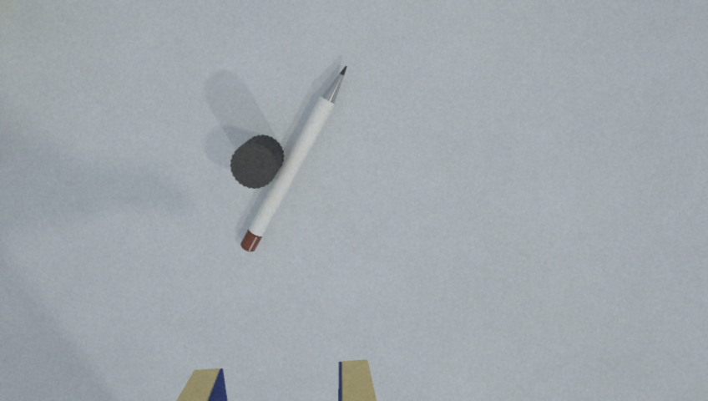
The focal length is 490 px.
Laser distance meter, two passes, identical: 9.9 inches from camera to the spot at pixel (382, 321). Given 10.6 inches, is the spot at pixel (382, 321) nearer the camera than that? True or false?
true
